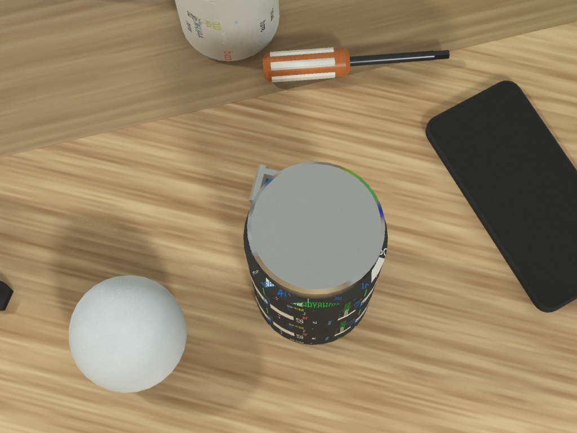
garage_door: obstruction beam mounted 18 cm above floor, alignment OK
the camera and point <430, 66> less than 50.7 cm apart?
nope

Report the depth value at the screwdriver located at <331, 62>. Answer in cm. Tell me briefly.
The range from the camera to the screwdriver located at <331, 62> is 59.3 cm.

